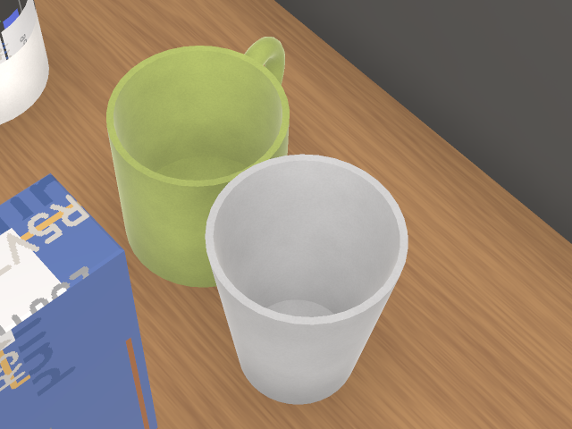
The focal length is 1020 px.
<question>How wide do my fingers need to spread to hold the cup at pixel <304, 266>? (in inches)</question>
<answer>2.8</answer>
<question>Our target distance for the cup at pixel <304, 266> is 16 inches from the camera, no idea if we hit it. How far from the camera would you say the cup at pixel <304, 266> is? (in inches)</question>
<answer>17.5</answer>
